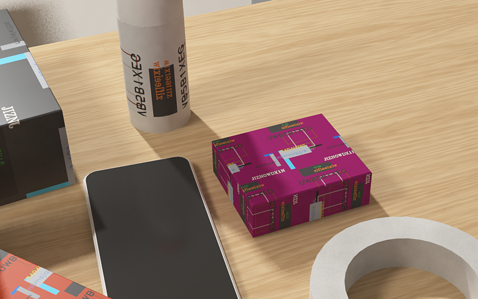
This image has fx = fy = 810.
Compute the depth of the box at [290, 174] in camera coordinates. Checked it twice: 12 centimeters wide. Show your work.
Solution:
Real size ≈ 12.0 cm, as given
Opposite edges: (225, 191), (355, 153)
Size in pixels = √((355 - 225)² + (191 - 153)²) = 135 px
Depth = focal length · real size / size in pixels = 810 · 12.0 / 135 = 72.0 cm
